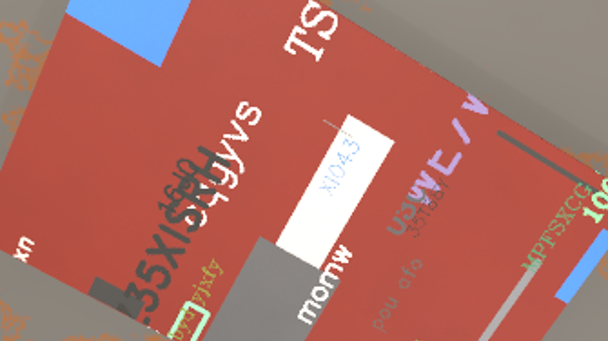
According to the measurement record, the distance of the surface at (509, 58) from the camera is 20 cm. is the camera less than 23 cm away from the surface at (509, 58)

yes

